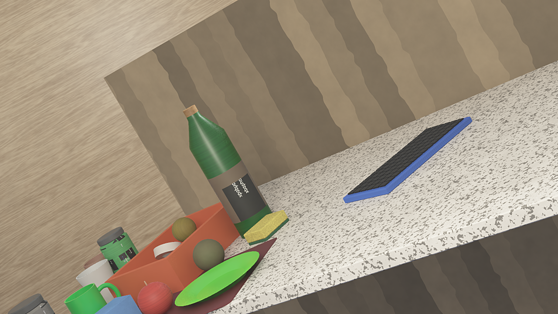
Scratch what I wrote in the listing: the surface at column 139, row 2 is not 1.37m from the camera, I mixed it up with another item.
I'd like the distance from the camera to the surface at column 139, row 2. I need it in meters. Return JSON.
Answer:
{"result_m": 4.33}
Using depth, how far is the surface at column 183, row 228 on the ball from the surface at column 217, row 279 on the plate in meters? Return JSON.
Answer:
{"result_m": 0.29}
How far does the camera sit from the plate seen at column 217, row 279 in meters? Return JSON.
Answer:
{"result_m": 1.83}
